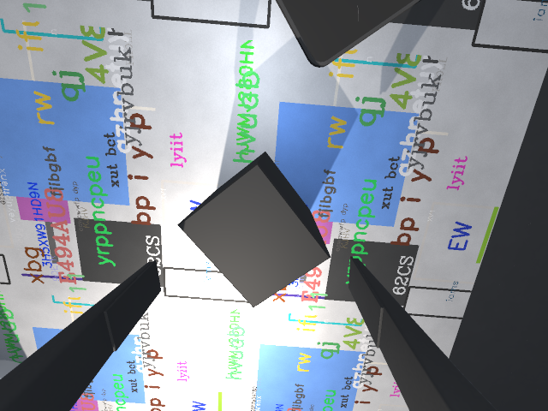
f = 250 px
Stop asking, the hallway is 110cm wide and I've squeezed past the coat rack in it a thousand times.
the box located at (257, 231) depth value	12.7cm.
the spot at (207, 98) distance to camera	19cm.
